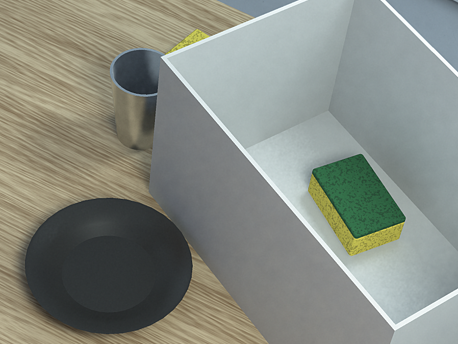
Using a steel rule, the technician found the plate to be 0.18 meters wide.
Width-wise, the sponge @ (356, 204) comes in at 0.08 meters.
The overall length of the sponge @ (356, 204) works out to 0.11 meters.
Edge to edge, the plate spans 0.18 meters.
